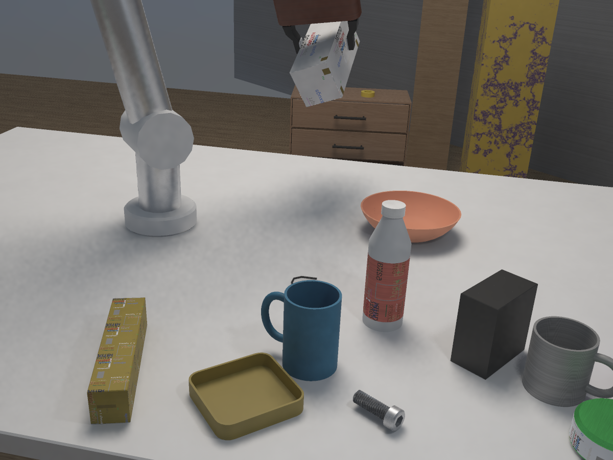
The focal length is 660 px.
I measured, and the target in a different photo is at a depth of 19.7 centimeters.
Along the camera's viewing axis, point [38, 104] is 505.5 centimeters out.
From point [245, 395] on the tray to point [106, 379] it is 15.3 centimeters.
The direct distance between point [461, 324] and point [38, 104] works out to 492.7 centimeters.
